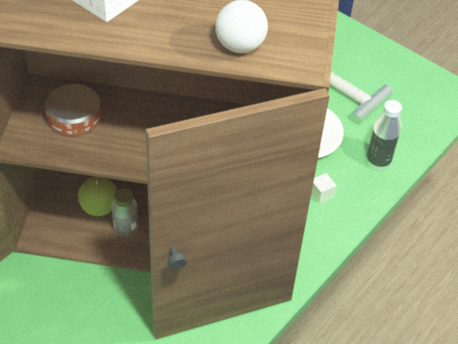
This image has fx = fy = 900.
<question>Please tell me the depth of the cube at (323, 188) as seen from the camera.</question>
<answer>Approx. 63.8 inches.</answer>
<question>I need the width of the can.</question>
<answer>Approx. 3.3 inches.</answer>
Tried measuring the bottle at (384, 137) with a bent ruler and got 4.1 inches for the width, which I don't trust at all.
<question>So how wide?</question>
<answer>Approx. 1.9 inches.</answer>
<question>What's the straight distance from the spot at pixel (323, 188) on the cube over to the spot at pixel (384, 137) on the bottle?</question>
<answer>Approx. 5.6 inches.</answer>
